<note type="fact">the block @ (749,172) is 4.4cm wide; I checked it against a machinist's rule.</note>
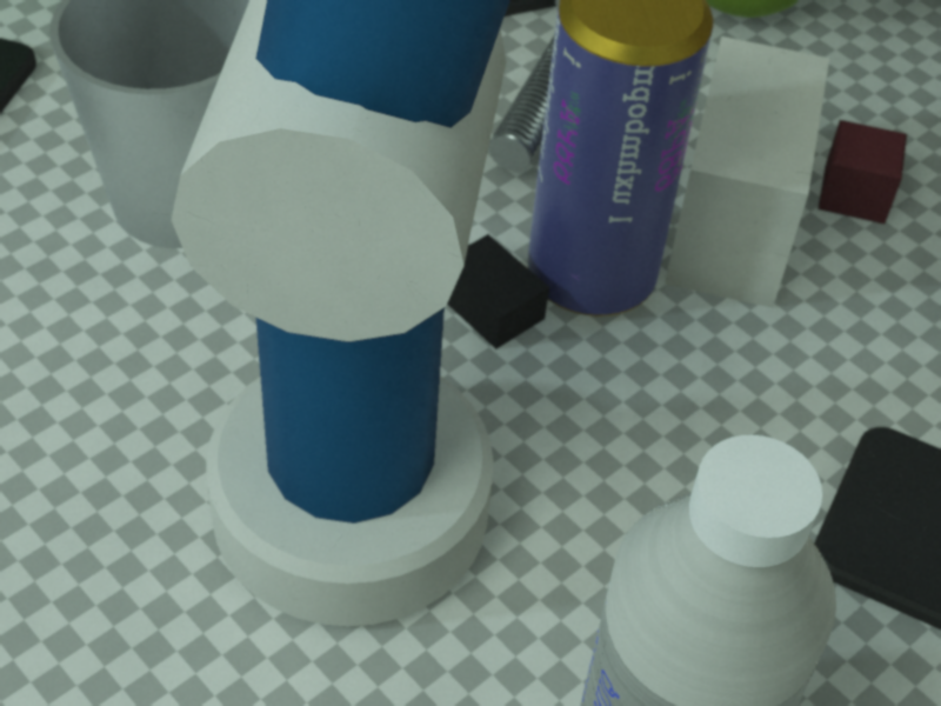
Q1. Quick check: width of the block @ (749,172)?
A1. 4.4cm.

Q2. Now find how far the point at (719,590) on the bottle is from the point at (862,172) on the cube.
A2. Roughly 30.4cm.

